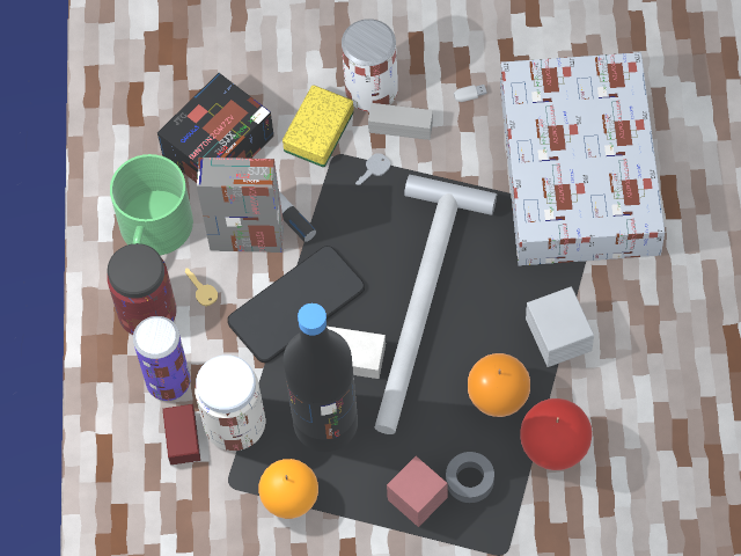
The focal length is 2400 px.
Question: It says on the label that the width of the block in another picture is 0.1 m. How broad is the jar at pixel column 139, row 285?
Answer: The jar at pixel column 139, row 285: about 0.07 m.

